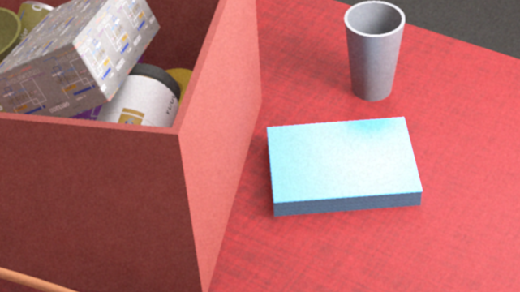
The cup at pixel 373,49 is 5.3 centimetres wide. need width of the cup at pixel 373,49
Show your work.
Physical size = 5.3 cm, as given
So the width is 5.3 cm.
